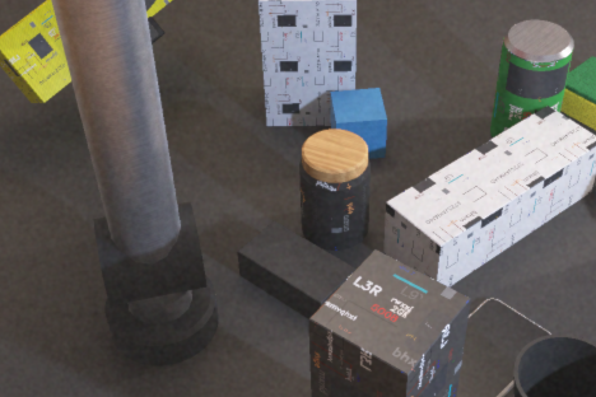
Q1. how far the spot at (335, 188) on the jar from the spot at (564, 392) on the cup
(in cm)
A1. 25.4 centimetres

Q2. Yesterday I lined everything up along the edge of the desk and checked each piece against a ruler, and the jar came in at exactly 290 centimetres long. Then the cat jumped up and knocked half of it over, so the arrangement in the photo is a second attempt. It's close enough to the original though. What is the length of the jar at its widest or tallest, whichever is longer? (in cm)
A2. 290 centimetres can't be right. It looks like about 11.1 centimetres.

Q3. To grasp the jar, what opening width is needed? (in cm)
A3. 6 centimetres

